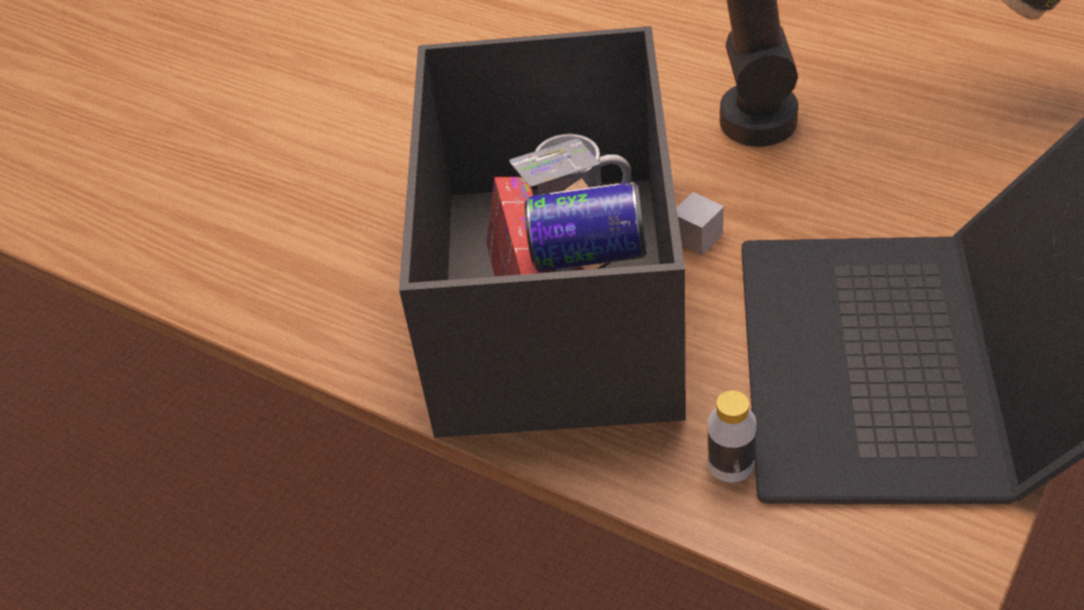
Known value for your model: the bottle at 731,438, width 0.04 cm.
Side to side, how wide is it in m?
That 0.04 cm doesn't fit this picture. I'd estimate 0.04 metres.

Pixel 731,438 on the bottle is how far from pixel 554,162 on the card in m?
about 0.38 metres

